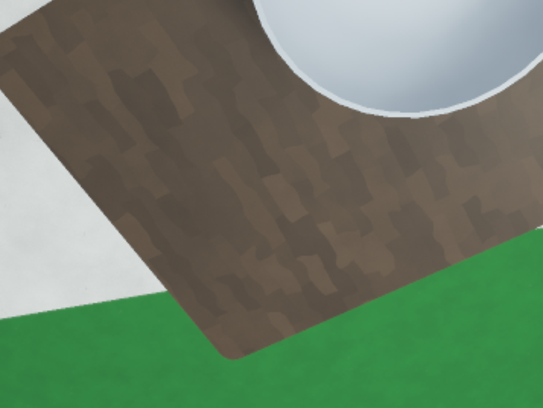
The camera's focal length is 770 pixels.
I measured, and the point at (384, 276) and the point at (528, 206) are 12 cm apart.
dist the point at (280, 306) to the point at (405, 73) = 22.1 cm
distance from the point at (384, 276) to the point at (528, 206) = 12 cm
